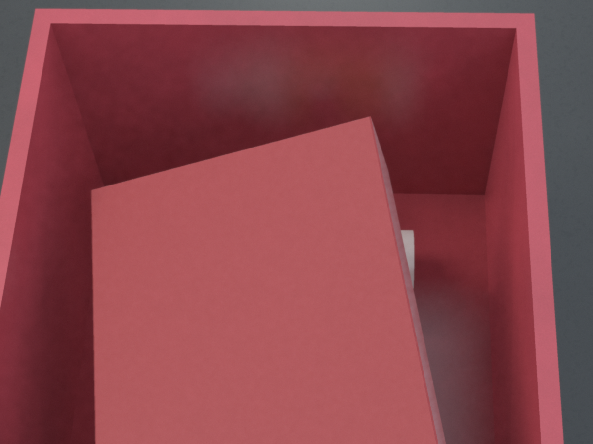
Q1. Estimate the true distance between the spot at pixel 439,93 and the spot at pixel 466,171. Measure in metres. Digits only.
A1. 0.084

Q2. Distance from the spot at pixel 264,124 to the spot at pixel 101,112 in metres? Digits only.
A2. 0.094

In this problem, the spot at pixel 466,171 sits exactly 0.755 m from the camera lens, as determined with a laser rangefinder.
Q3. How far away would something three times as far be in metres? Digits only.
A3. 2.265

